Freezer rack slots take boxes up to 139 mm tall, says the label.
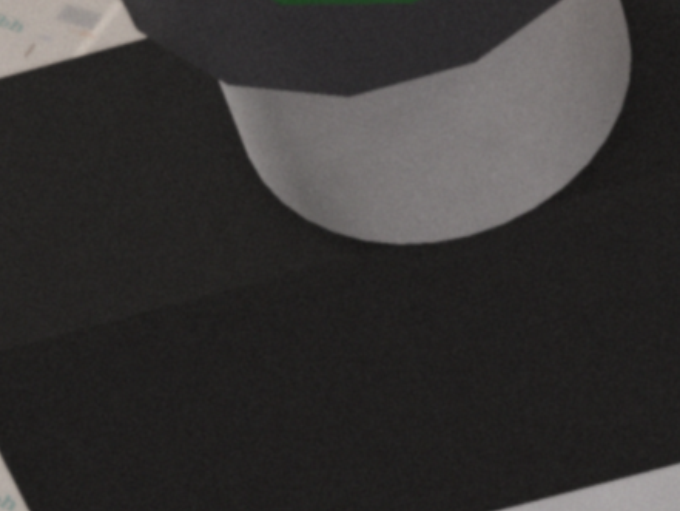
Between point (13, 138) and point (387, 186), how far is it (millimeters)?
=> 58 mm
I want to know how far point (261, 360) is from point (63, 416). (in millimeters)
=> 25 mm
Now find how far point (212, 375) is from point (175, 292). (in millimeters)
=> 14 mm
